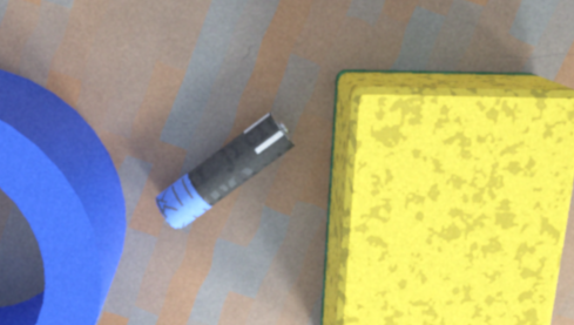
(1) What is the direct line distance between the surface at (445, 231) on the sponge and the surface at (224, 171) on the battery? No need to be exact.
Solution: Somewhere around 3 in.
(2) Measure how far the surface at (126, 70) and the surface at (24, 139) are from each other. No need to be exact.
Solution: Around 2 in, point to point.
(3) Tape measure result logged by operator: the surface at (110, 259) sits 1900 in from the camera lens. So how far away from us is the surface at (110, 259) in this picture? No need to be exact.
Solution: 1900 in can't be right. It looks like about 8 in.
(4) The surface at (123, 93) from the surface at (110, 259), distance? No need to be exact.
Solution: Just about 2 in.
